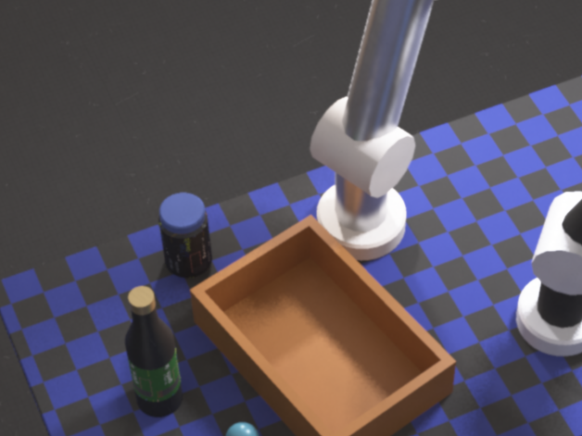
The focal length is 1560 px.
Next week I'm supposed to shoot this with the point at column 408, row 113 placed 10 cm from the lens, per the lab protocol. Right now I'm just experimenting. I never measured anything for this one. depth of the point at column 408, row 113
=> 317 cm from the camera.
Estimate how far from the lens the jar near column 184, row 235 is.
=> That's 206 cm.
